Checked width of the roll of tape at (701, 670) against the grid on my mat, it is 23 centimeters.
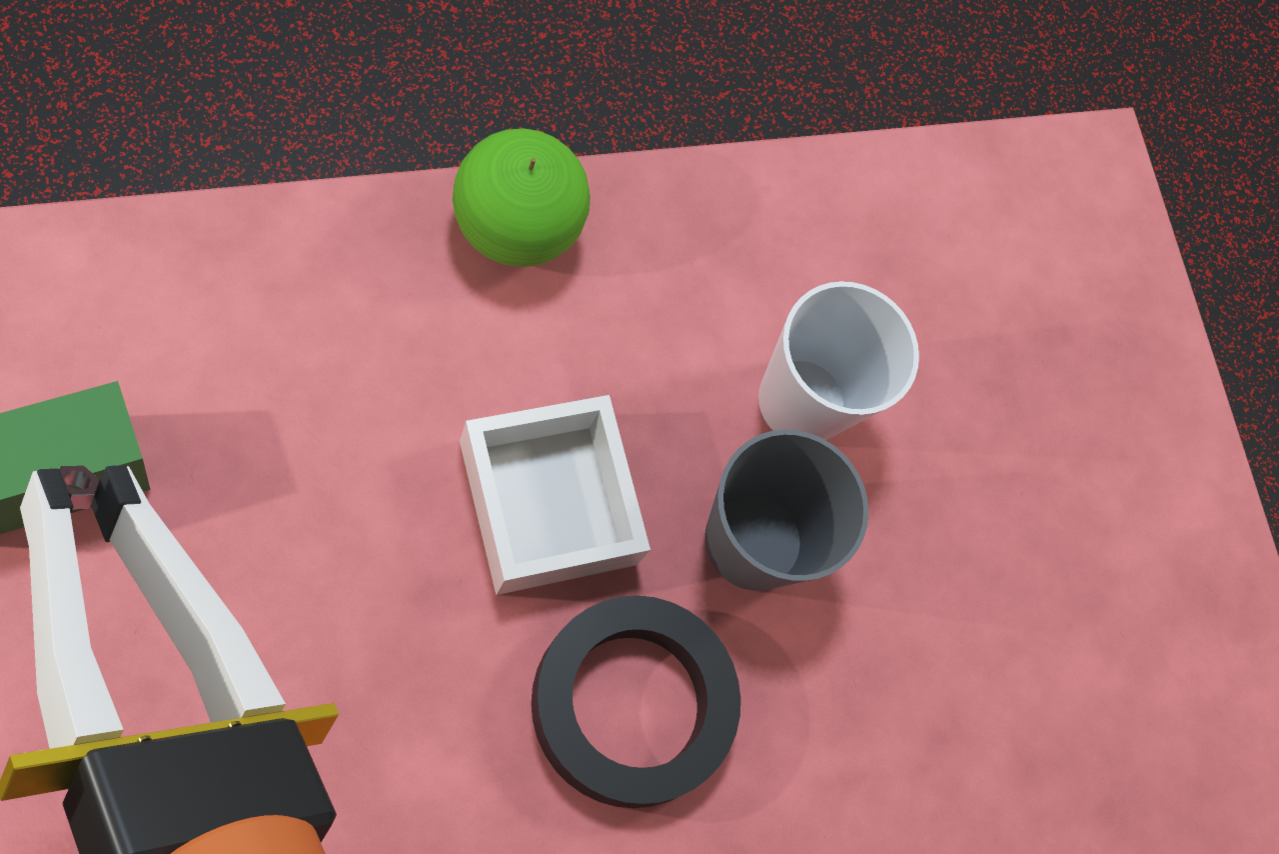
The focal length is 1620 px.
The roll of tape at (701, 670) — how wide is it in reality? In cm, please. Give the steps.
True span ≈ 23.0 cm (from the question)
So the width is 23.0 cm.
